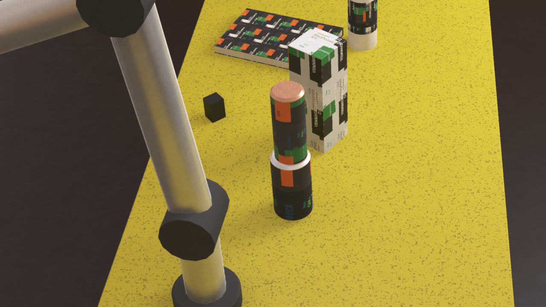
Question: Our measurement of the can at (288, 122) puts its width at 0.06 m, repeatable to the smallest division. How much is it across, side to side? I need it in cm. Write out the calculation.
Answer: Physical size = 6.0 cm (as stated)
There's nothing to calculate: the width is 6.0 cm.
